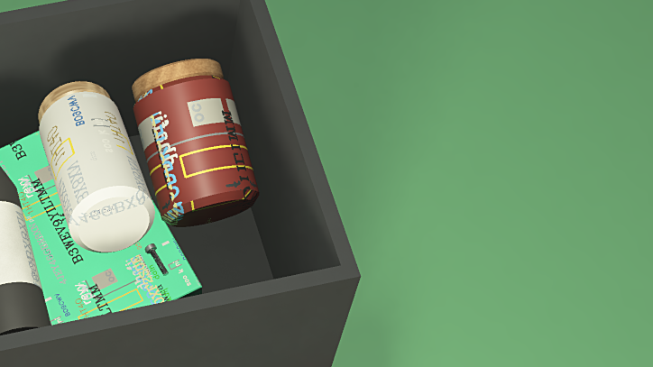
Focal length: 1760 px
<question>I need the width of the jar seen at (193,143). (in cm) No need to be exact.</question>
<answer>8</answer>
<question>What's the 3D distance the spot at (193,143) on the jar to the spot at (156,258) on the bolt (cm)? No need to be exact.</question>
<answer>10</answer>
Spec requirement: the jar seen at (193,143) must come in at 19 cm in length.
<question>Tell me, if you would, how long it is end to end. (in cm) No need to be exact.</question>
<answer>14</answer>
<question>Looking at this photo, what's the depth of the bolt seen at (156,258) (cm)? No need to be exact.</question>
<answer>144</answer>
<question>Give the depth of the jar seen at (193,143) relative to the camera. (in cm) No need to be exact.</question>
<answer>142</answer>
